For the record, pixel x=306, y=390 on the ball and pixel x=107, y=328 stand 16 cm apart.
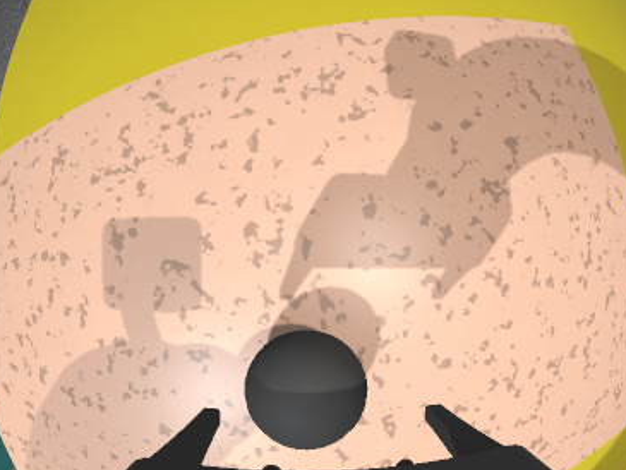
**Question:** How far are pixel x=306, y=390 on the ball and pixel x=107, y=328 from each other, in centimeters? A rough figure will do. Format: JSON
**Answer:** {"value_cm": 16}

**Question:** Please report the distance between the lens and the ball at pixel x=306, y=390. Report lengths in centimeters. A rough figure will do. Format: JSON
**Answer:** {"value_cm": 14}

